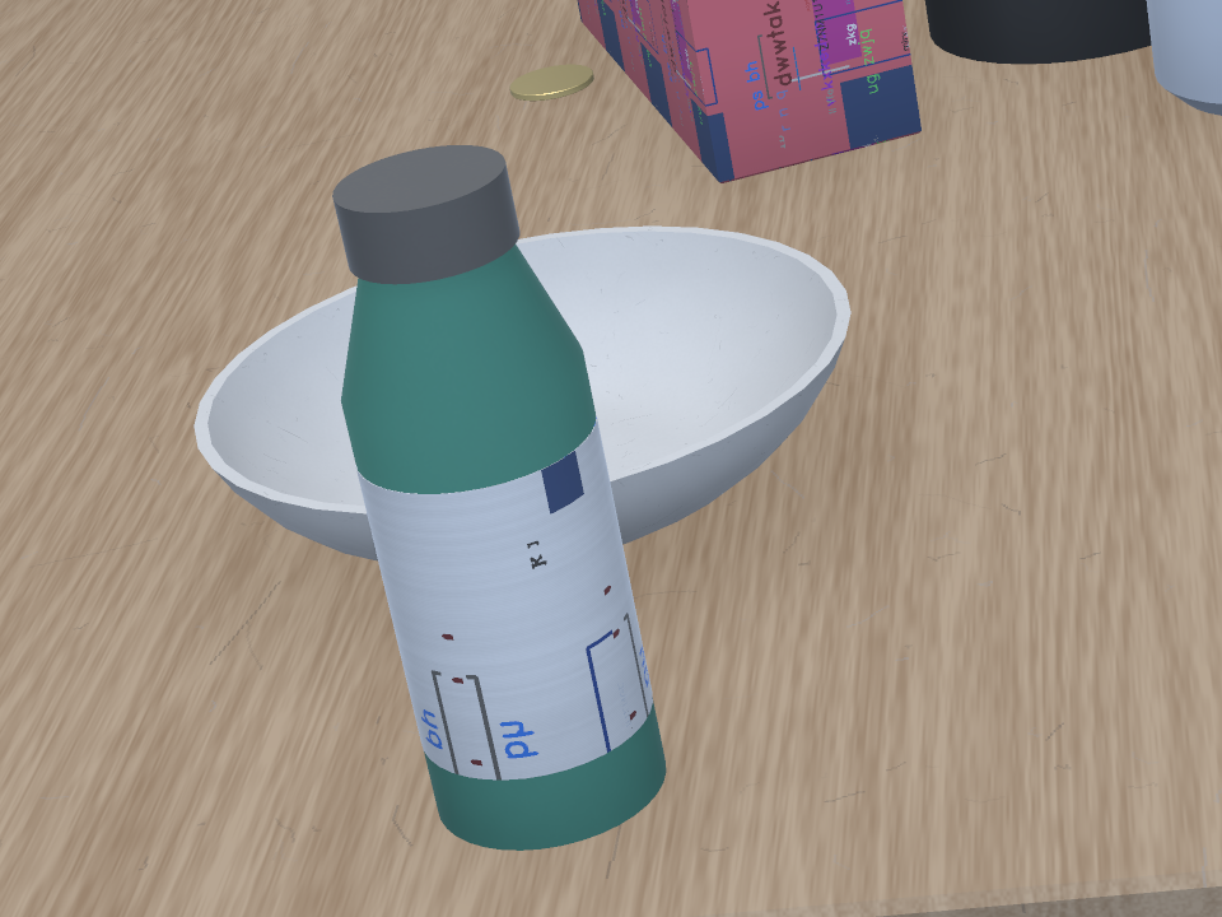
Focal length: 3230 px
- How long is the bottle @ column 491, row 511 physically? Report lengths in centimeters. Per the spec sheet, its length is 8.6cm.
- The answer is 8.6cm.
